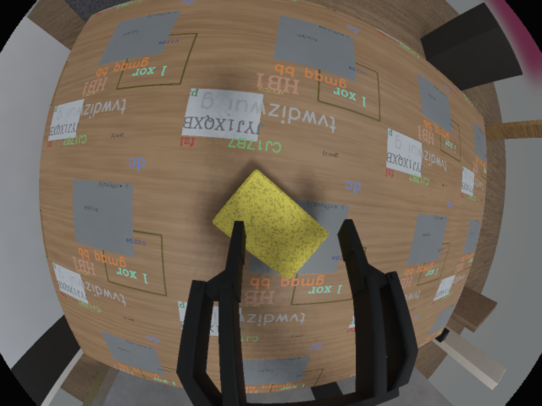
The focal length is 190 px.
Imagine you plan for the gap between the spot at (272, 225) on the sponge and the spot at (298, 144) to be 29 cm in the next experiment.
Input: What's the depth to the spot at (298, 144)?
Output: 18.8 cm
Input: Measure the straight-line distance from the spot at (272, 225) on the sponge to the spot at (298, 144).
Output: 8.7 cm
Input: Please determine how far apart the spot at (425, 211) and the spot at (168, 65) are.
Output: 39.6 cm
